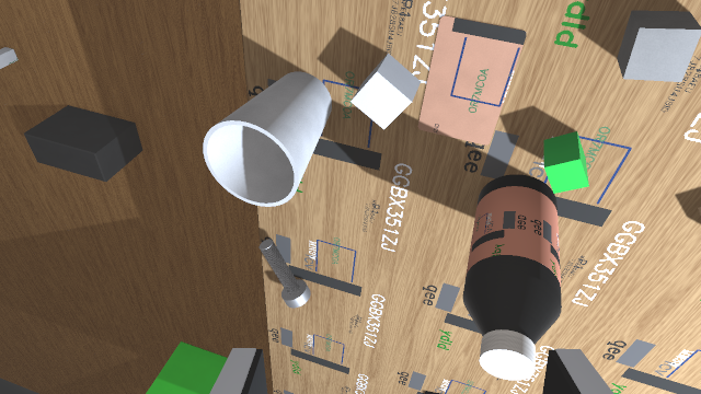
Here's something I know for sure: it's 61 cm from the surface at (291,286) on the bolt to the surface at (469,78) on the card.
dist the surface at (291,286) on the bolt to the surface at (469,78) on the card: 61 cm.
